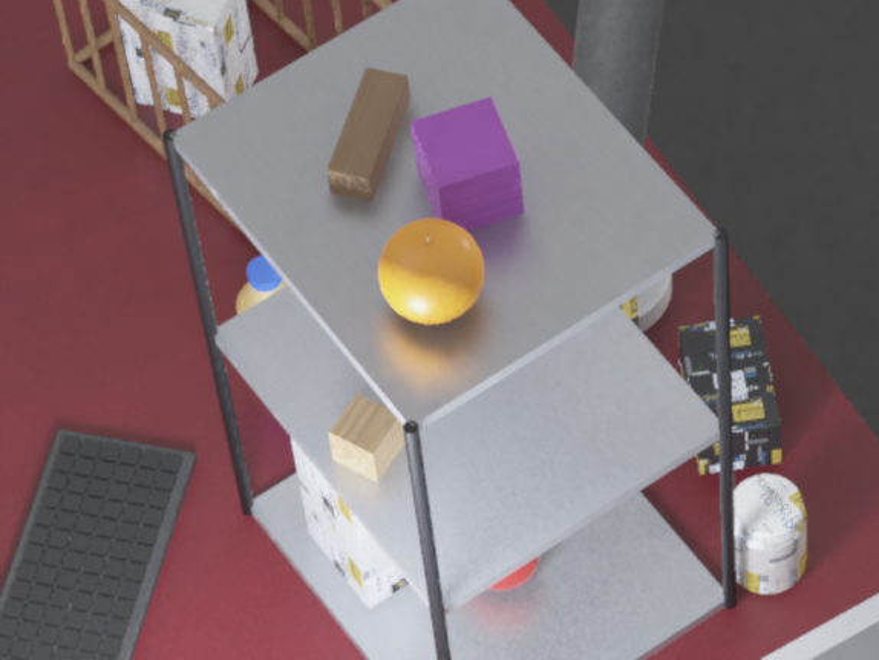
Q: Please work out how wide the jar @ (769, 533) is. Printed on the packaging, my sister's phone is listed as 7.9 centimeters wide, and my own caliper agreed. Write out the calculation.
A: Depth ≈ 359.3 cm
Endpoints: (735, 534), (804, 534)
Size in pixels = 804 - 735 = 69 px
Focal length ≈ 4180 px
Physical size = depth · size in pixels / focal length = 359.3 · 69 / 4180 = 5.9 cm
